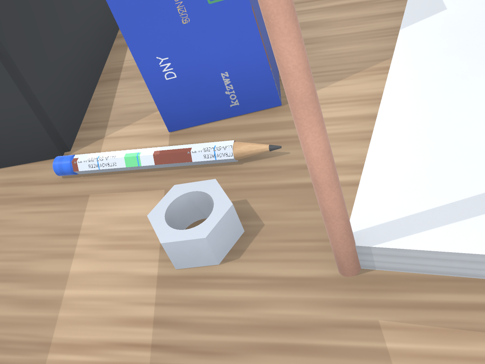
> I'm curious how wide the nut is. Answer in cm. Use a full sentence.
The nut measures 3.2cm across.
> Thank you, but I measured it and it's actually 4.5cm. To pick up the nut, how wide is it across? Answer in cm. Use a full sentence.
In reality, the nut is 4.5cm wide.
